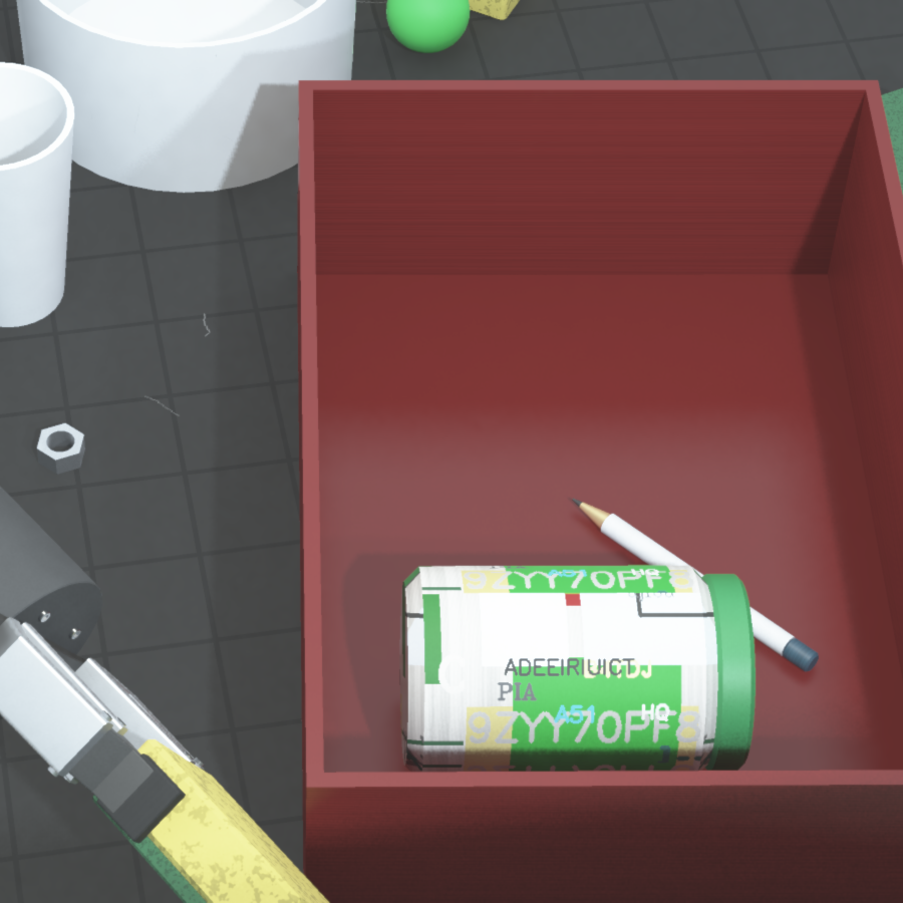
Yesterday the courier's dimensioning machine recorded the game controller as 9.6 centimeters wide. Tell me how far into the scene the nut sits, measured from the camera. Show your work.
Actual span ≈ 2.1 cm
Edges: (37, 451), (85, 446)
Apparent span = √((85 − 37)² + (451 − 446)²) = 48 px
Focal length ≈ 2800 px
Depth = focal length × actual span ÷ apparent span = 2800 × 2.1 ÷ 48 = 122.5 cm
